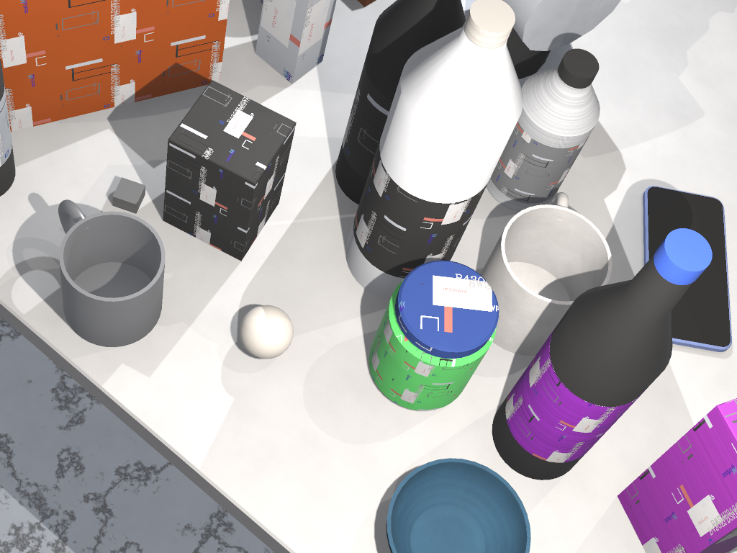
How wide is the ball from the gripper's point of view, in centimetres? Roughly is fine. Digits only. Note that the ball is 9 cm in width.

9

